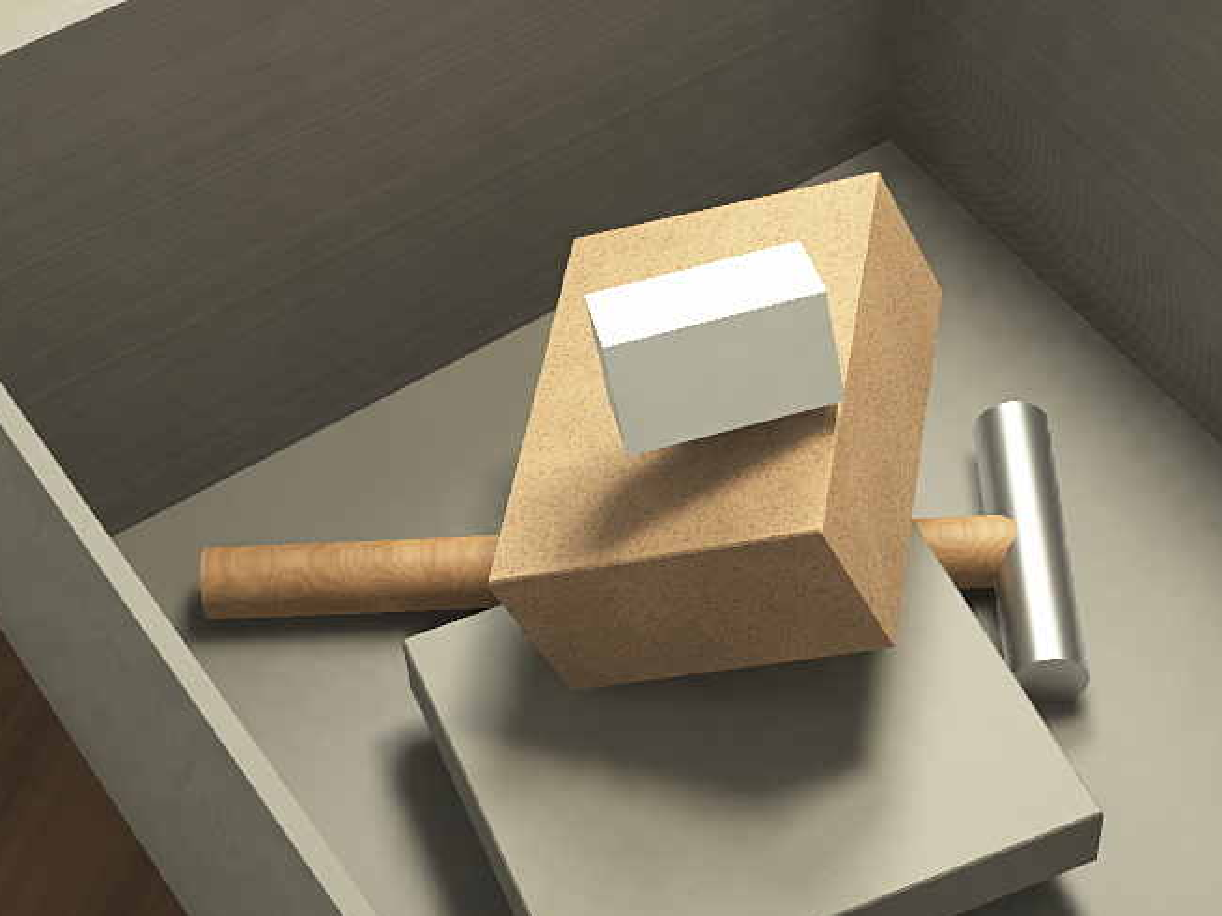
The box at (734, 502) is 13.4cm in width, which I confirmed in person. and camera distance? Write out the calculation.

Actual span = 13.4 cm (your figure)
Opposite edges: (532, 405), (918, 456)
Span in pixels = sqrt((918 - 532)^2 + (456 - 405)^2) = 389 px
Focal length: about 2590 px
Distance = focal length * actual span / span in pixels = 2590 * 13.4 / 389 = 89.2 cm
